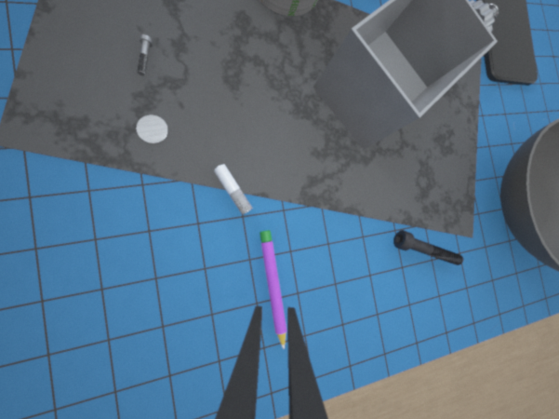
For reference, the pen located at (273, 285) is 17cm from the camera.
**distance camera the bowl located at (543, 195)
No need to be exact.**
It's 26cm away.

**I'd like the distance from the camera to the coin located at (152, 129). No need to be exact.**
That's 16cm.

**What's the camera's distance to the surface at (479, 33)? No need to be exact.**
The depth is 18cm.

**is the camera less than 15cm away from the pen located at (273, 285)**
no

